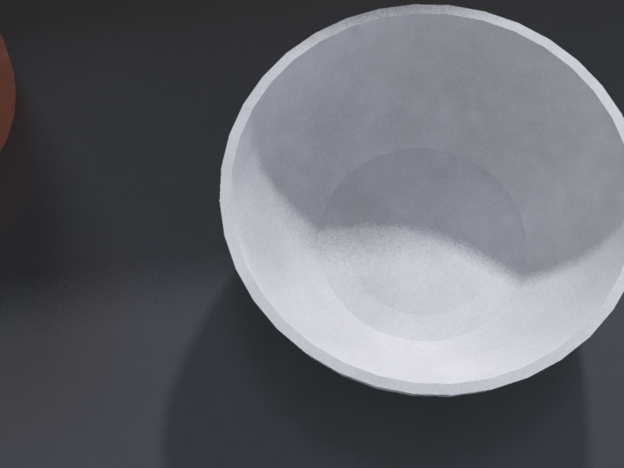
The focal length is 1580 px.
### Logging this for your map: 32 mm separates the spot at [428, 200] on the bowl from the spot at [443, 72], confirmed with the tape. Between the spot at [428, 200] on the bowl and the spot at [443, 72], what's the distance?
32 mm

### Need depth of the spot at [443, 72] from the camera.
393 mm

